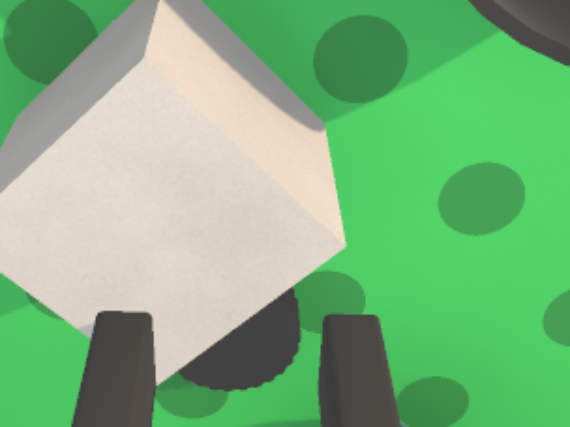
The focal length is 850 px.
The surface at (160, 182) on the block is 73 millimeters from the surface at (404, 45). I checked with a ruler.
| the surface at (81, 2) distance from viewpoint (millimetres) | 184 |
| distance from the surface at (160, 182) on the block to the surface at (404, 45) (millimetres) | 73 |
